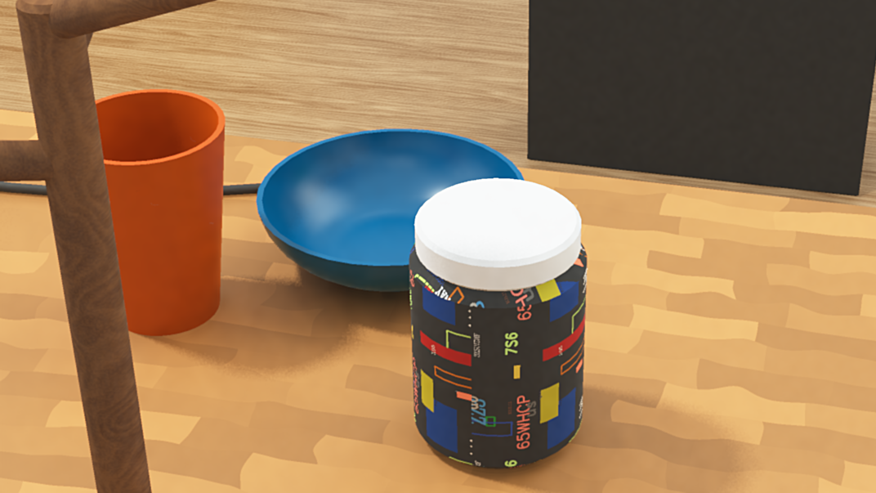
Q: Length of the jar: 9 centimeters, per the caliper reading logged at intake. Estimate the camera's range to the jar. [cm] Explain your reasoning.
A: Actual size = 9.0 cm (as stated)
Edge pixels: (497, 179), (497, 468)
Size in the image = 468 - 179 = 289 px
Focal length ≈ 1600 px
Depth = focal length × actual size / size in the image = 1600 × 9.0 / 289 = 49.8 cm
